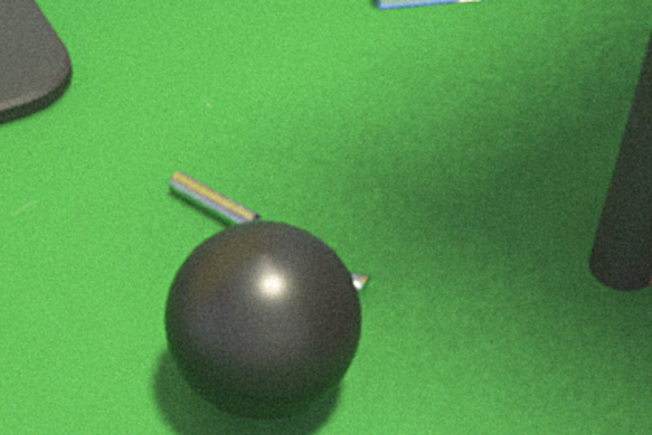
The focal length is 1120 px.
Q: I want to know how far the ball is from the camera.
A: 29.3 centimeters.
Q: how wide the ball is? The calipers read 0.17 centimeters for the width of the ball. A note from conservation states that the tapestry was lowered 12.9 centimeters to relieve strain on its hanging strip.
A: That 0.17 centimeters doesn't fit this picture. I'd estimate 5.4 centimeters.
